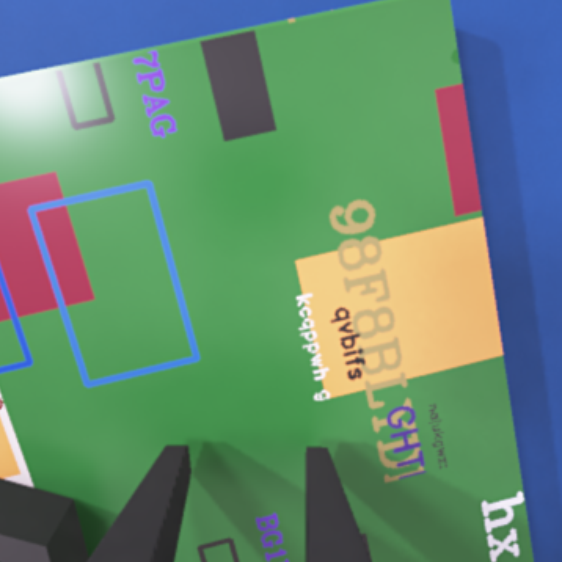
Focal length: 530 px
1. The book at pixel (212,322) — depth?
119 mm.
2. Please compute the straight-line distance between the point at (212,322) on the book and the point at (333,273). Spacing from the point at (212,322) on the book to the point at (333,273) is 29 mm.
29 mm.
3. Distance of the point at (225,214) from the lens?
115 mm.
